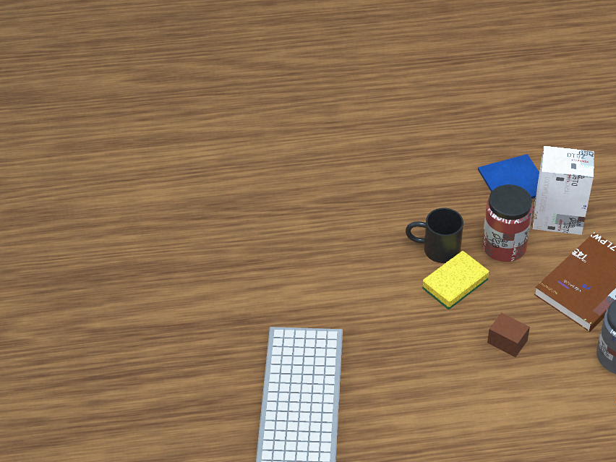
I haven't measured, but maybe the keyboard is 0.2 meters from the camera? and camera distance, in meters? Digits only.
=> 2.1
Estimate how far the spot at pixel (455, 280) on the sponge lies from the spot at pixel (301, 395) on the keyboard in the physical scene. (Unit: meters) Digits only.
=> 0.4
